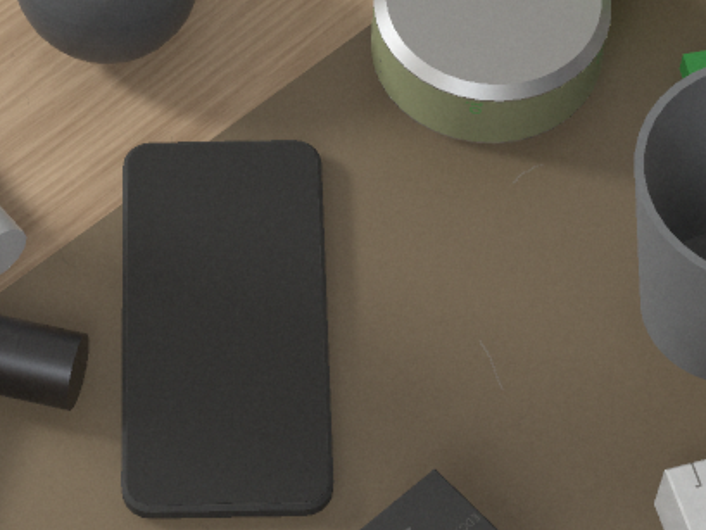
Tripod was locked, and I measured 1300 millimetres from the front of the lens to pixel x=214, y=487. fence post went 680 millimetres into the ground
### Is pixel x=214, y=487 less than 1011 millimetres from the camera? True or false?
false

